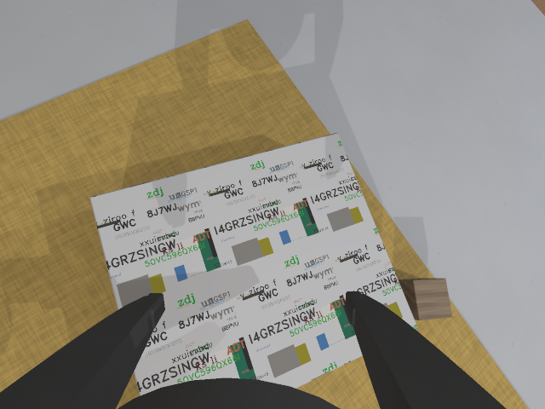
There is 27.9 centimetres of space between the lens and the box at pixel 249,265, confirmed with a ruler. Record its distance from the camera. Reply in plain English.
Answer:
Along the camera's viewing axis, the box at pixel 249,265 is 27.9 centimetres out.
